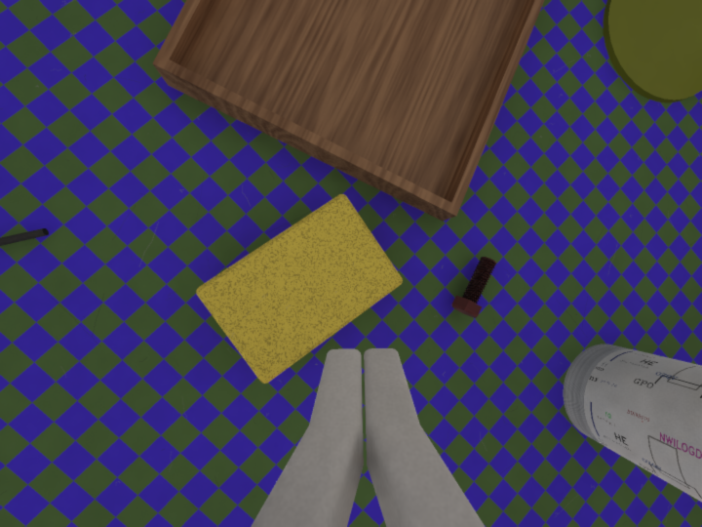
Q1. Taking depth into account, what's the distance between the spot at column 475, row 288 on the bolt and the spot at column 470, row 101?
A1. 118 millimeters

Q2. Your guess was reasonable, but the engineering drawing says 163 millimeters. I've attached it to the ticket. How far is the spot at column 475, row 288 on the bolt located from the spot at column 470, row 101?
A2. 163 millimeters

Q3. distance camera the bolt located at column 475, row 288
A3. 249 millimeters

